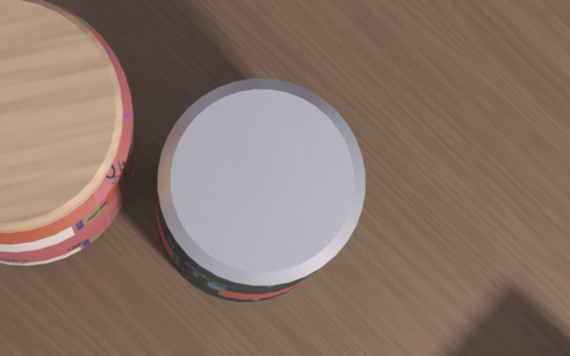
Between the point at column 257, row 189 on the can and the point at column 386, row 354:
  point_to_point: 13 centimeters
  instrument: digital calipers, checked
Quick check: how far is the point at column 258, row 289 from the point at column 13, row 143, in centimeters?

~8.8 cm

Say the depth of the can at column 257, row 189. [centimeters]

~62.2 cm

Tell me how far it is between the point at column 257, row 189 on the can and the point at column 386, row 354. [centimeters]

13 cm

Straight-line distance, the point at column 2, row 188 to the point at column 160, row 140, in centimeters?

~13.1 cm

